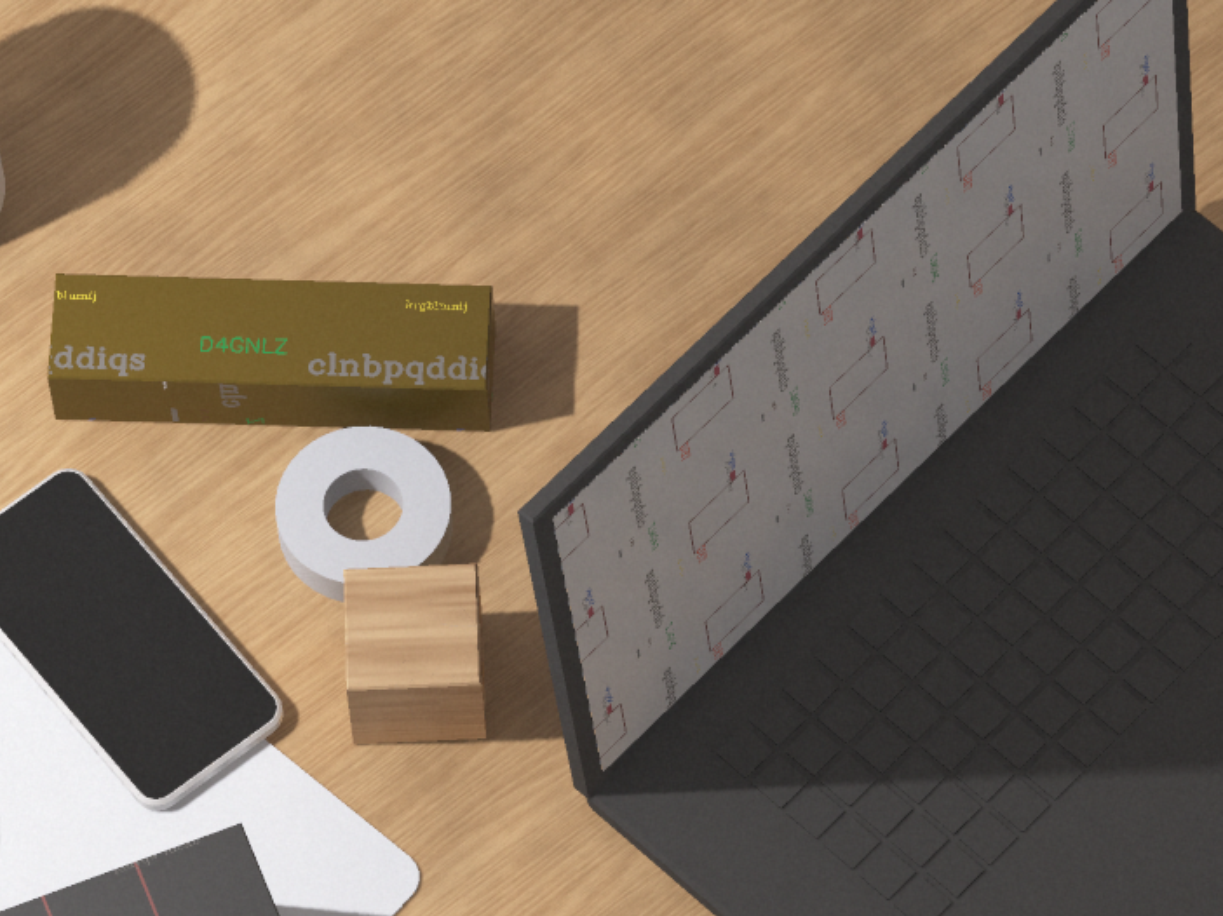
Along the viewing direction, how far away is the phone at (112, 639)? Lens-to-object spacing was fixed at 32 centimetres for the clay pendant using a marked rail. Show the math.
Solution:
Real size ≈ 6.9 cm
Opposite edges: (47, 694), (178, 582)
Size in the image = √((178 - 47)² + (694 - 582)²) = 172 px
Focal length ≈ 7560 px
Depth = focal length × real size / size in the image = 7560 × 6.9 / 172 = 303.3 cm
